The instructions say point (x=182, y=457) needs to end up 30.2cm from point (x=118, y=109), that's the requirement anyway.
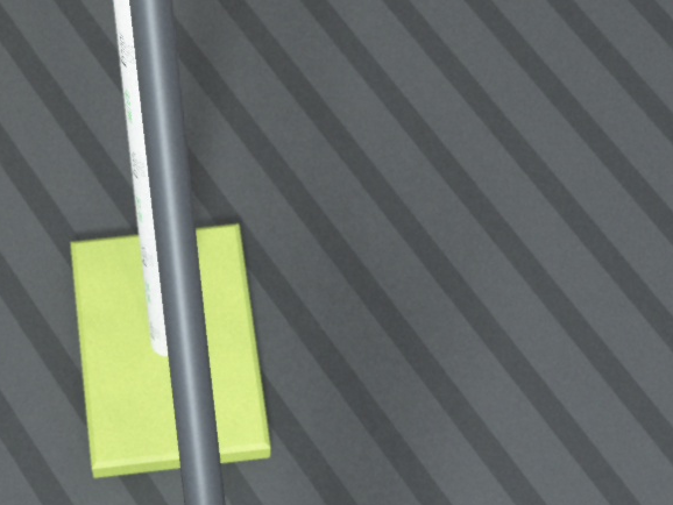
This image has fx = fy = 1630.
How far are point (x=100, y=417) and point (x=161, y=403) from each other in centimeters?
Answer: roughly 2.5cm
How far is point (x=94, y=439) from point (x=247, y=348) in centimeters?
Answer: Roughly 7.3cm in a straight line.
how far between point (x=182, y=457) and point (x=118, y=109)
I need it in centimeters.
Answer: About 41.5cm apart.
